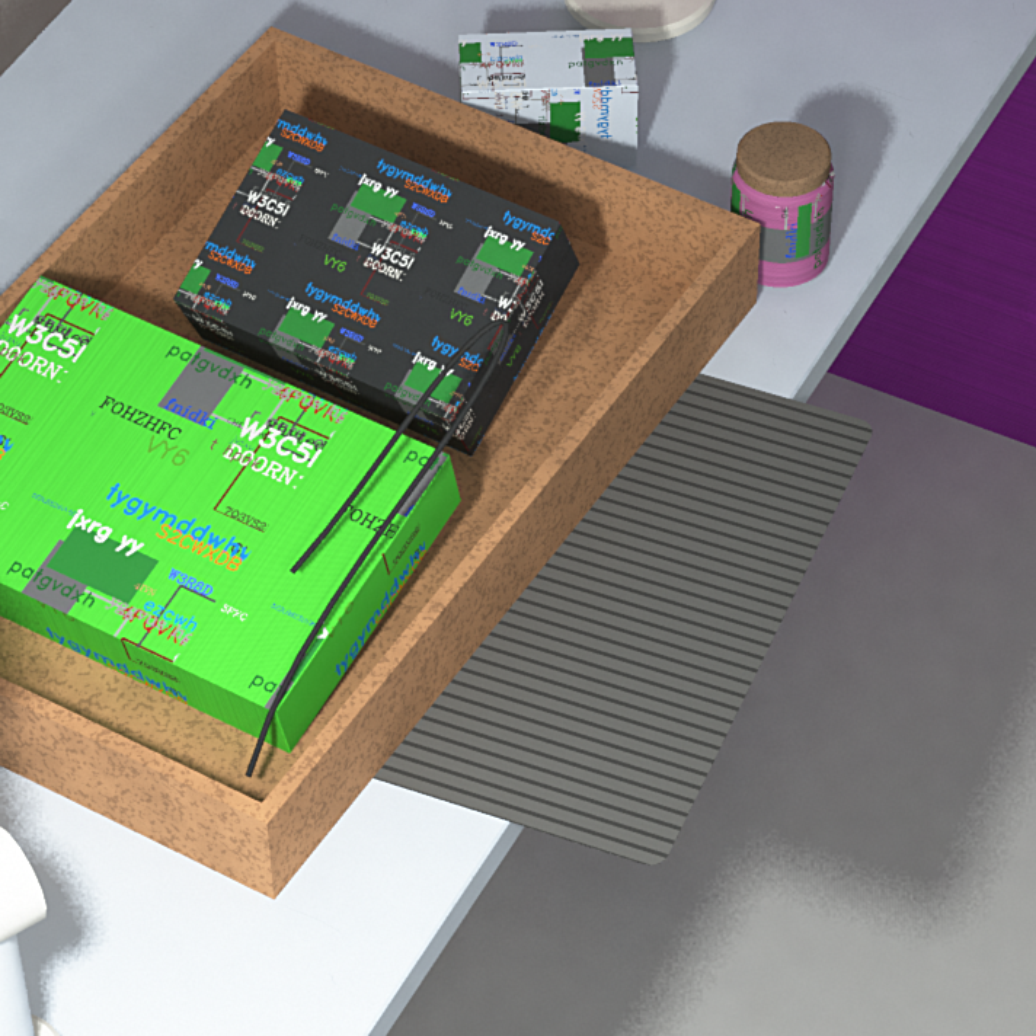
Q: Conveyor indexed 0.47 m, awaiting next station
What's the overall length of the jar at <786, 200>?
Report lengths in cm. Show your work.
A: Distance from the camera ~ 267.3 cm
Opposite edges: (782, 121), (782, 287)
Size in the image = 287 - 121 = 166 px
Focal length ~ 3870 px
True size = distance from the camera * size in the image / focal length = 267.3 * 166 / 3870 = 11.5 cm
